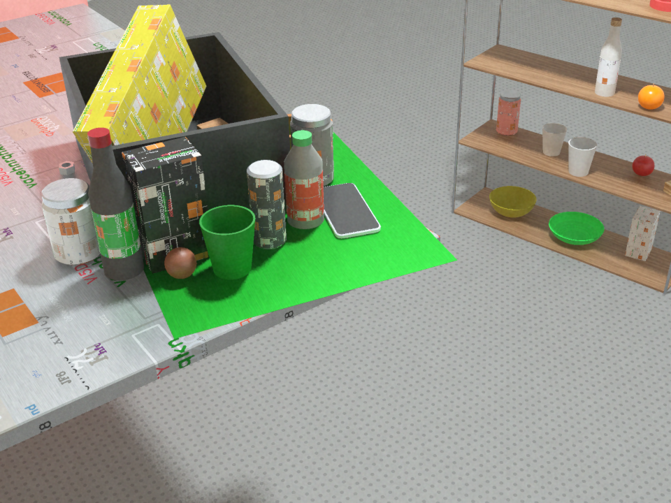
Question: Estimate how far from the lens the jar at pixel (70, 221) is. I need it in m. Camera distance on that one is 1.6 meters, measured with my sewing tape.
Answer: 1.6 meters

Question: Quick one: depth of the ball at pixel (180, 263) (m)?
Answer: about 1.58 meters

